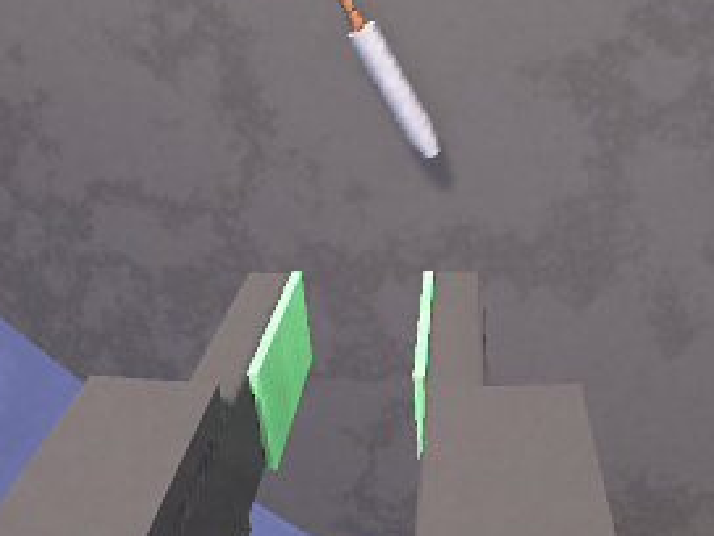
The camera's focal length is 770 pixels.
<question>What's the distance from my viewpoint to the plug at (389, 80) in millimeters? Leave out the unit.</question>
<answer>208</answer>
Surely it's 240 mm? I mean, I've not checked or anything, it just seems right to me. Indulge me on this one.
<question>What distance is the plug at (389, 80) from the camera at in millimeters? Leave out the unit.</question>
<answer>208</answer>
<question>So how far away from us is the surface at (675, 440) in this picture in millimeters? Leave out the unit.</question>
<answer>266</answer>
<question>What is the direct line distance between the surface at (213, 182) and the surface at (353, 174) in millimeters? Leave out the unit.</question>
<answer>45</answer>
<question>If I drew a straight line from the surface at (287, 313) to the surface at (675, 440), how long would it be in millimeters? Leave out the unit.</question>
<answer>201</answer>
